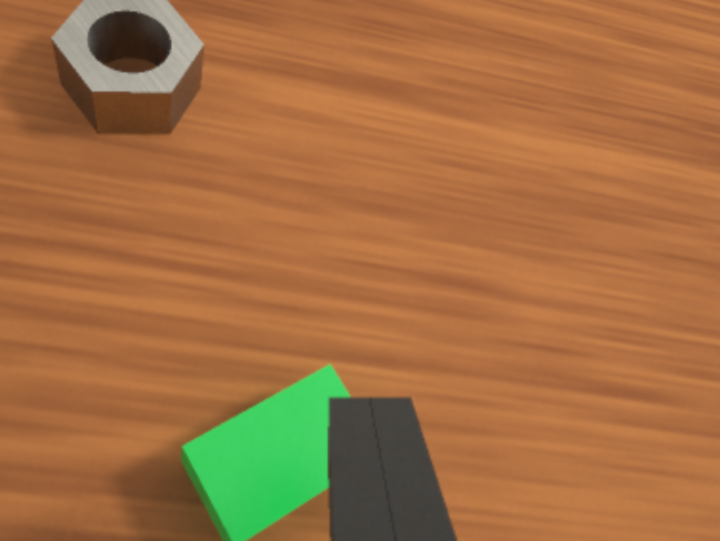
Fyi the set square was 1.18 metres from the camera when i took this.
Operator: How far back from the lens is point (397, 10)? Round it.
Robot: 0.26 metres
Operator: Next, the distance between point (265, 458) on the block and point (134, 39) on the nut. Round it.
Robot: 0.14 metres
